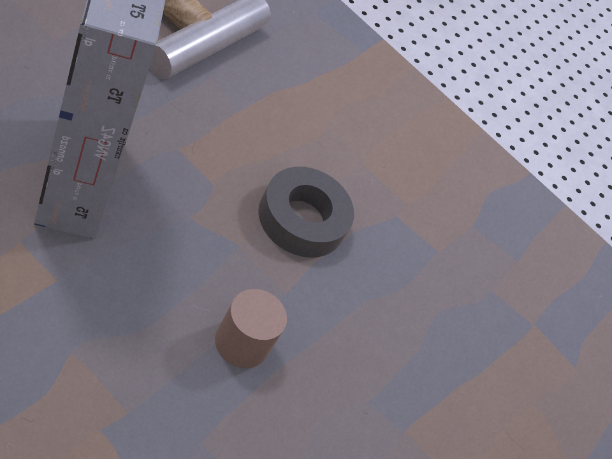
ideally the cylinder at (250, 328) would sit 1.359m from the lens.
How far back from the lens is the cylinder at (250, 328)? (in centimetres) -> About 62.5 cm
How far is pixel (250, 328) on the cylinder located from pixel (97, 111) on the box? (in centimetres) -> About 15.7 cm
